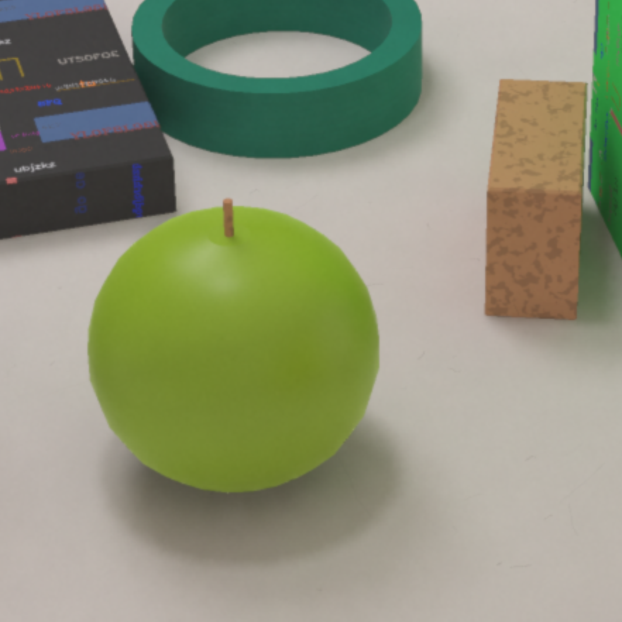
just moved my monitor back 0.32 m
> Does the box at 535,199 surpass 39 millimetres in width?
No.
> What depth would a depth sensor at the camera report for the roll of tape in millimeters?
831
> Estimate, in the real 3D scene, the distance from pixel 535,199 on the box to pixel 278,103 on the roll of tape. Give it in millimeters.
120
